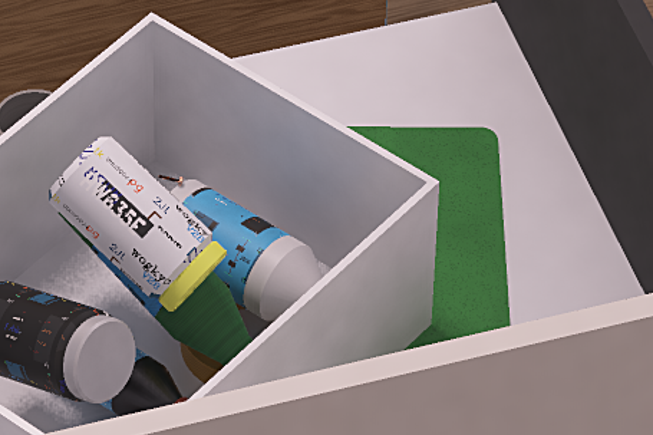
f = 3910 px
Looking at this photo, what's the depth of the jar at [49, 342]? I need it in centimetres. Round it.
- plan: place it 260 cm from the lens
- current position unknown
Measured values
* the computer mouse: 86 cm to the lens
300 cm from the camera.
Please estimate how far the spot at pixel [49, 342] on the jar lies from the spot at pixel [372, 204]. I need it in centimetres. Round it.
31 cm
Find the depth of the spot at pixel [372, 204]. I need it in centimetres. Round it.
About 316 cm from the camera.
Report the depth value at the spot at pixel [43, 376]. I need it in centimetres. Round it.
I'd say 301 cm.
